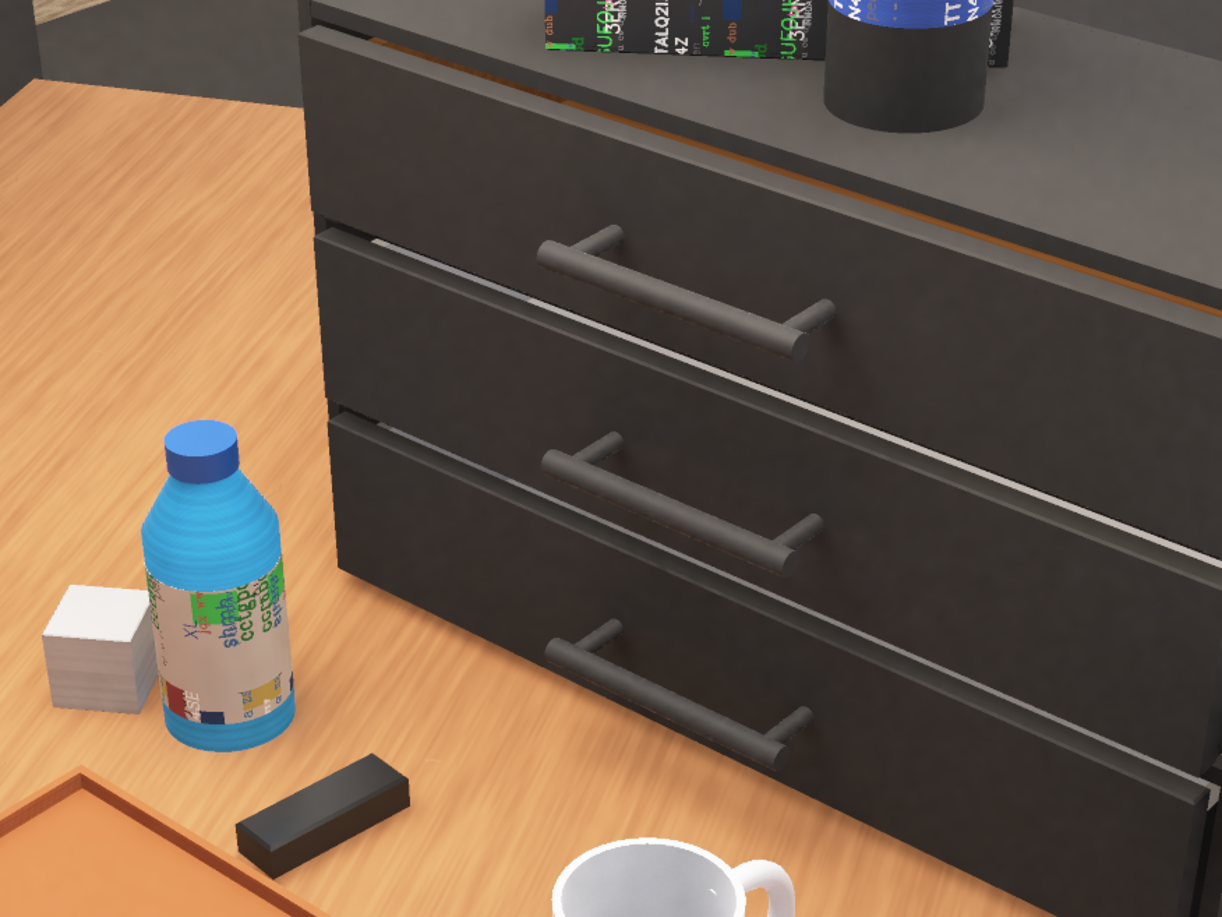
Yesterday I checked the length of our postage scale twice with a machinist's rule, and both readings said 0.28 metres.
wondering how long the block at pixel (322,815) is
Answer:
0.07 metres
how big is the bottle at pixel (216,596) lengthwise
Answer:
0.15 metres
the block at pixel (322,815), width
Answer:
0.03 metres
